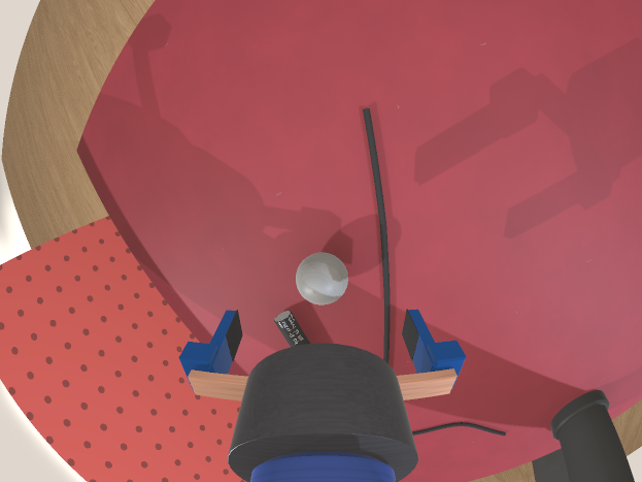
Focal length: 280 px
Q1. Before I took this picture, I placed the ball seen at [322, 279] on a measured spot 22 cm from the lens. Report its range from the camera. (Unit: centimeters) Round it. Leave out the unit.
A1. 22

